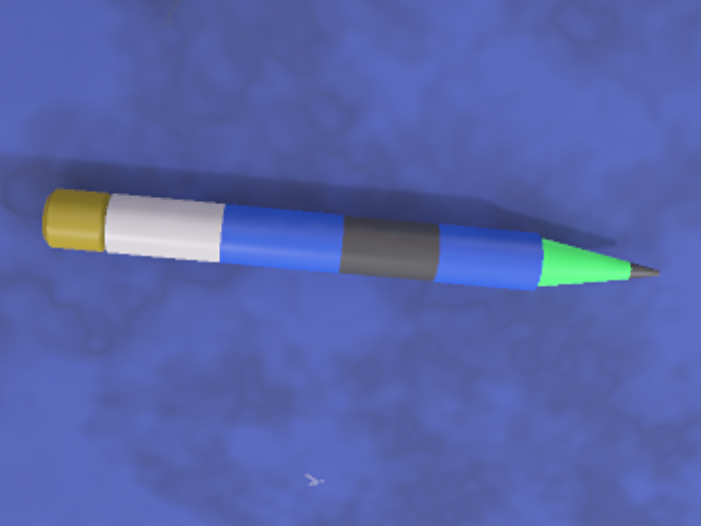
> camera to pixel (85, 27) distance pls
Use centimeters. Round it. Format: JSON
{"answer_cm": 13}
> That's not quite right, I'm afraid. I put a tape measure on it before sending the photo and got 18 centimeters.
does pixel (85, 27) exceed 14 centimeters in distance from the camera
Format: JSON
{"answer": true}
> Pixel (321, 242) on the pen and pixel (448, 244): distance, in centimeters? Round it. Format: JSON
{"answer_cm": 3}
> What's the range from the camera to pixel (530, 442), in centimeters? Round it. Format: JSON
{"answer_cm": 22}
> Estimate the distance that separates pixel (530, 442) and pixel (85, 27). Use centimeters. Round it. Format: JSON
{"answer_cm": 14}
